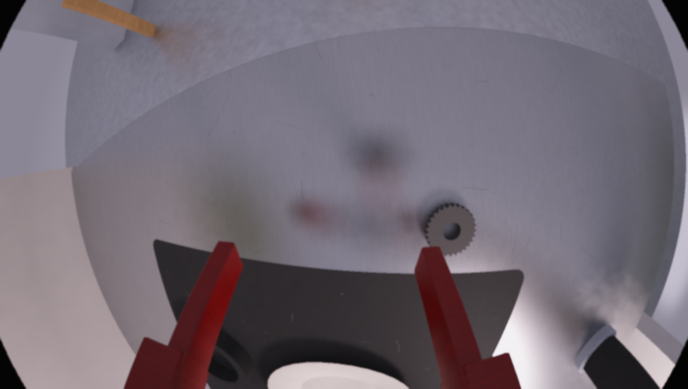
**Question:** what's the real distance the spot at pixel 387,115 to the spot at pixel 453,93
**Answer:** Approx. 5 centimeters

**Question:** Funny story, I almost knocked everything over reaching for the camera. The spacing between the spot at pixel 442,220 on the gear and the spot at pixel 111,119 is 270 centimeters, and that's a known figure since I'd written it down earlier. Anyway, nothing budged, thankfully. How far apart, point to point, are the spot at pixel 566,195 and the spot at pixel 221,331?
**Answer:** Approx. 40 centimeters

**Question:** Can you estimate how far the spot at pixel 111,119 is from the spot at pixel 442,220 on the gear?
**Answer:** 270 centimeters

